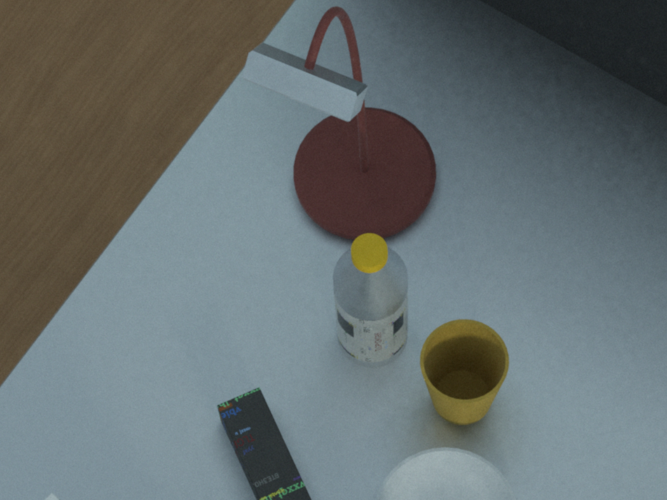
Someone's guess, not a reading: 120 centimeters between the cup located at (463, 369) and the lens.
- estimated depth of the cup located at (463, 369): 199 centimeters.
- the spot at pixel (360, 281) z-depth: 185 centimeters.
